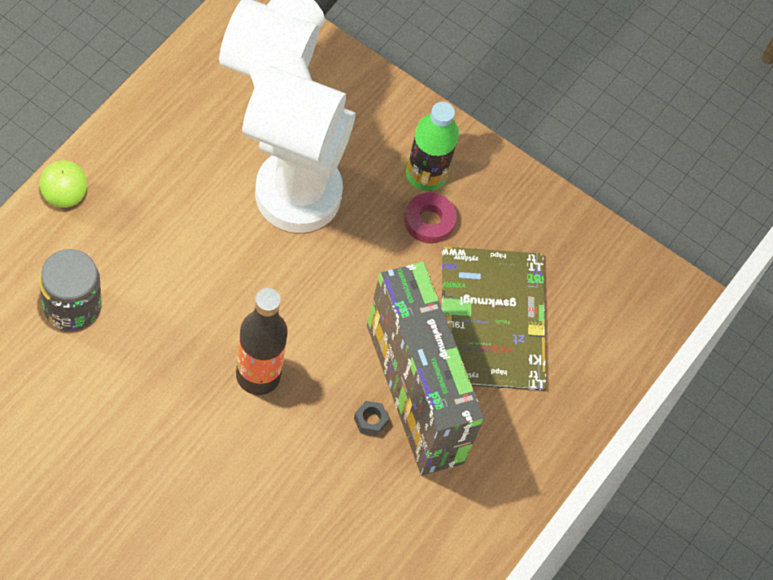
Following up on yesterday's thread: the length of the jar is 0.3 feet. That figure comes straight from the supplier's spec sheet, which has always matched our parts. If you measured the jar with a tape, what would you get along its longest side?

0.3 feet.

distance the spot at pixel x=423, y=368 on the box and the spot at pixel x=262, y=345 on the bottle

0.5 feet.

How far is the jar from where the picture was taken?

6.2 feet.

